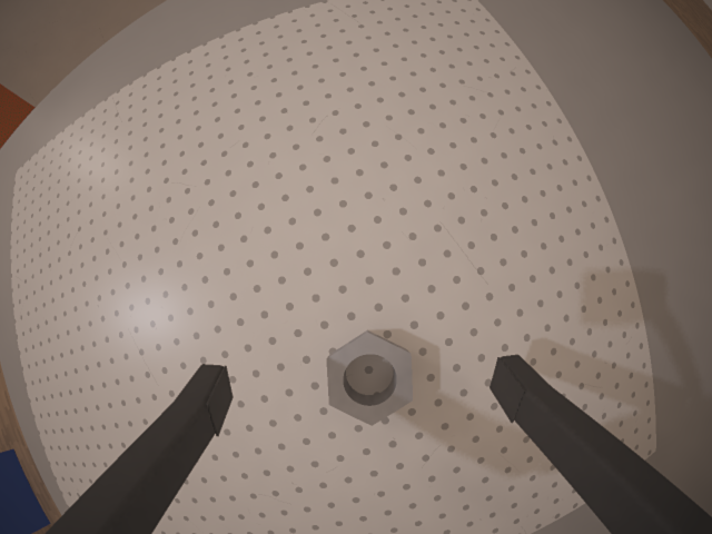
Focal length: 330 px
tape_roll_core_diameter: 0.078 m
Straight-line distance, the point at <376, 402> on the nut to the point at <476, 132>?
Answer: 0.135 m
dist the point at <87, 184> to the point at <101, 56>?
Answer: 0.137 m
